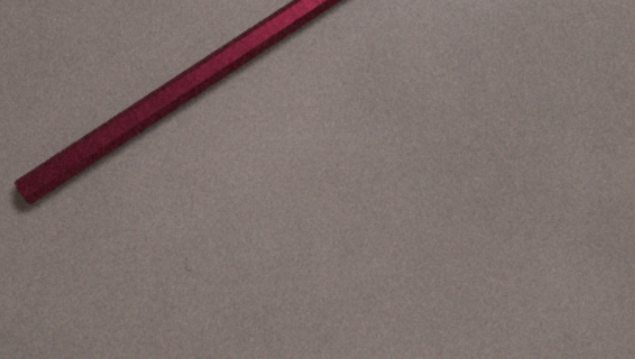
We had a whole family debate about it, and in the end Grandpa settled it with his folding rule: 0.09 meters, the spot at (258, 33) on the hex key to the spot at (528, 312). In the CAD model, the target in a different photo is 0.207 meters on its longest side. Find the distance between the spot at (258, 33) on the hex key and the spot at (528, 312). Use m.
0.09 meters
